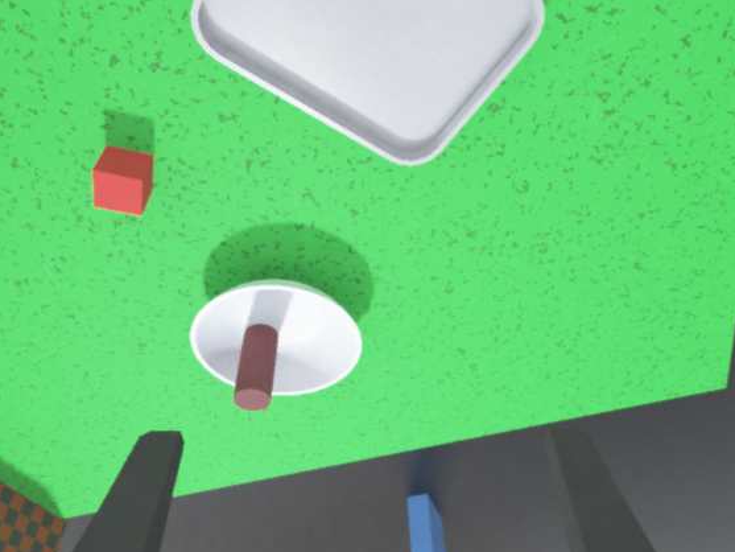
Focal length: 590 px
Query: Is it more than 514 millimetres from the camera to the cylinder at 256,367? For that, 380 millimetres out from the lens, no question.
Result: no
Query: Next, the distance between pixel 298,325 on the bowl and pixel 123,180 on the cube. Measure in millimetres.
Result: 159 millimetres
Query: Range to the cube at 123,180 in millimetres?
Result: The camera is 303 millimetres from the cube at 123,180.
